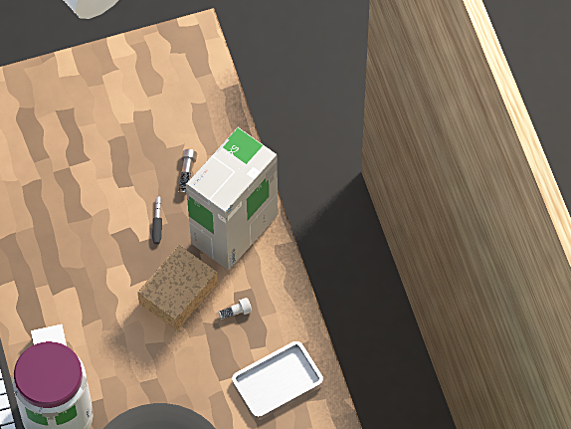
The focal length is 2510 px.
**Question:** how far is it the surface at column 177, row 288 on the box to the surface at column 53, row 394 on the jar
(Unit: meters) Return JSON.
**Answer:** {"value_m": 0.24}

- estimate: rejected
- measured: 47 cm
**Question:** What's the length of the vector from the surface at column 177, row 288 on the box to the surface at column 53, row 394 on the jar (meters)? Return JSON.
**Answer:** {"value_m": 0.47}

